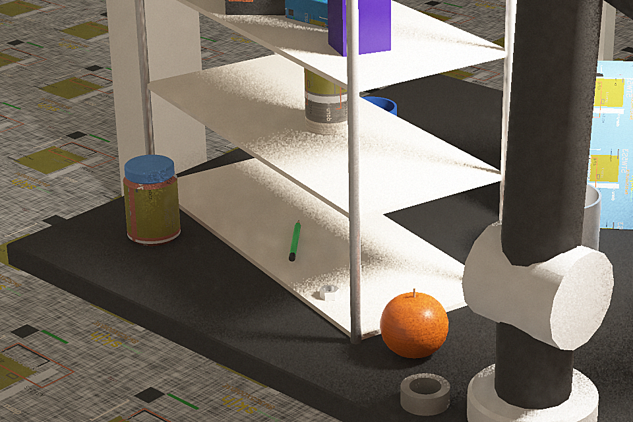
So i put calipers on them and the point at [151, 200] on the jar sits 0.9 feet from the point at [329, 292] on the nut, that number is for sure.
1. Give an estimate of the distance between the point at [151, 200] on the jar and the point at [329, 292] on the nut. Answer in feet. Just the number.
0.9
